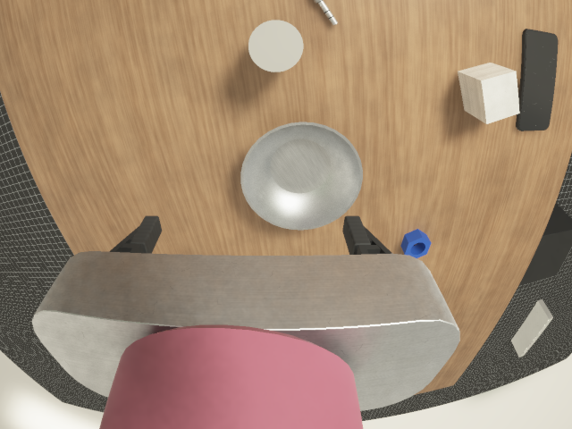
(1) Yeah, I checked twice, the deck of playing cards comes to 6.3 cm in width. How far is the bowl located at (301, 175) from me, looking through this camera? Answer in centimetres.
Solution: 37.7
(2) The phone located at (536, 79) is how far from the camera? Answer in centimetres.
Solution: 28.8
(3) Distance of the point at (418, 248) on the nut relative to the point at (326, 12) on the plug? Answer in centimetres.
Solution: 35.2
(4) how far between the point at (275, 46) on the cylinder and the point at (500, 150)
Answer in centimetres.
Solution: 34
